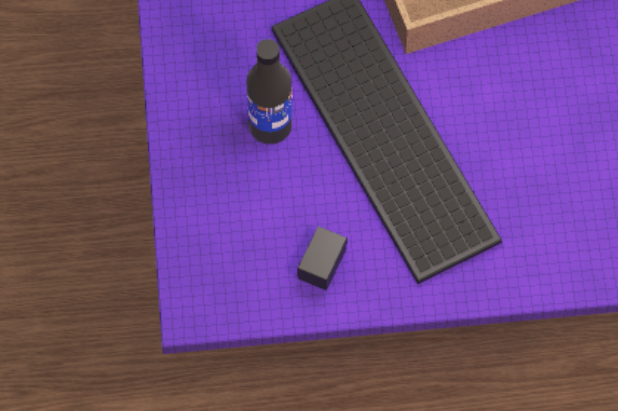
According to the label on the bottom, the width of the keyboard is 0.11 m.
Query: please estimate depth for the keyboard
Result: about 3.16 m
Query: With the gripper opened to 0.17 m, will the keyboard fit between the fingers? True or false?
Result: true
